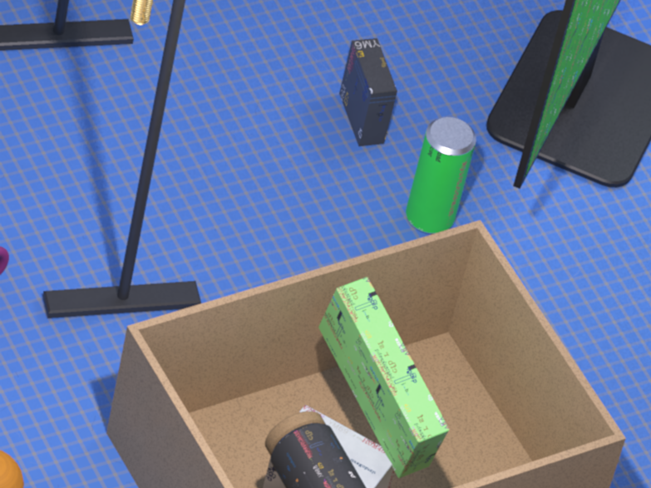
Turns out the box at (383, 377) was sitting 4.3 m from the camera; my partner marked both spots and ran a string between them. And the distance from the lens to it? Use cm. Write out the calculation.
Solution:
Distance = 430.0 cm (from the question)
Answer: 430.0 cm
